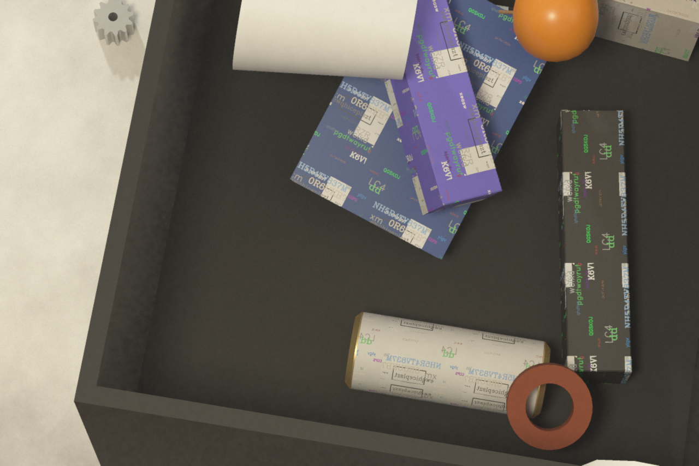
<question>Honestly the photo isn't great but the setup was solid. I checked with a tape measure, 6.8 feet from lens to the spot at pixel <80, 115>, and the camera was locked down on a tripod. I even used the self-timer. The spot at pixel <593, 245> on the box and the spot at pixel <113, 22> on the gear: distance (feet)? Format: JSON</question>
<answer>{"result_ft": 1.5}</answer>
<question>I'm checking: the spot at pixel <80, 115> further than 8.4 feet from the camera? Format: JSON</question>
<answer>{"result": false}</answer>
